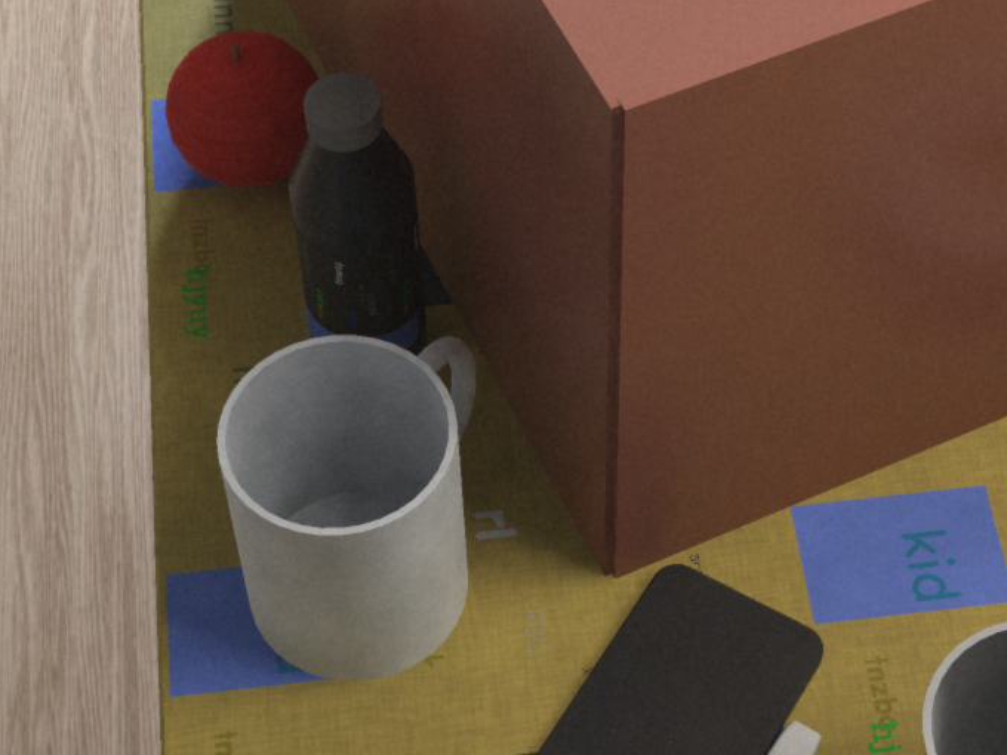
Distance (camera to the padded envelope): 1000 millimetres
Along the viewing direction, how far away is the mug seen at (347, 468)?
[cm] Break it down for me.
Actual size ≈ 14.1 cm
Endpoints: (338, 680), (348, 335)
Size in pixels = sqrt((348 - 338)^2 + (680 - 335)^2) = 345 px
Focal length ≈ 2490 px
Depth = focal length * actual size / size in pixels = 2490 * 14.1 / 345 = 101.8 cm
